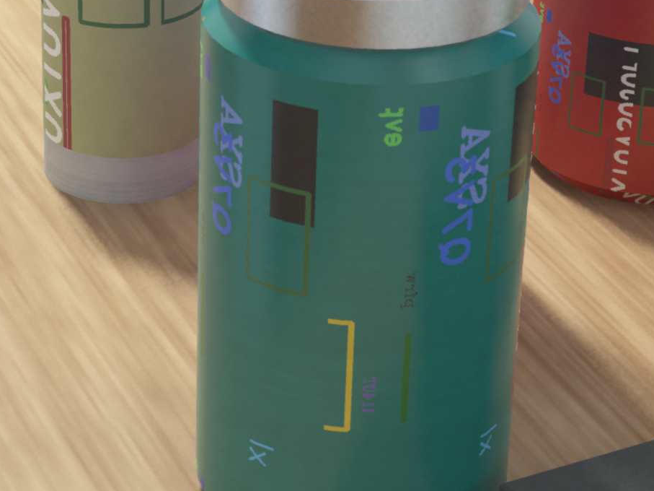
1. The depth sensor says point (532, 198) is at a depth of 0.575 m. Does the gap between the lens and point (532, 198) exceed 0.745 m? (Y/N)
N.
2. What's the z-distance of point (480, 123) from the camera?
Roughly 0.412 m.
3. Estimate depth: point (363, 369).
Roughly 0.426 m.
